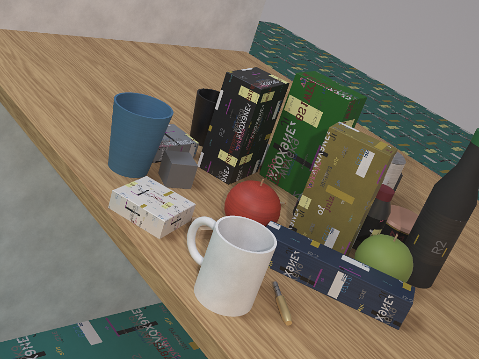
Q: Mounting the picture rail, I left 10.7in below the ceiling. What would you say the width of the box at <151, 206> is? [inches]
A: 3.8
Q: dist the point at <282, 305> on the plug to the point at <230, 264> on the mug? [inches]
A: 4
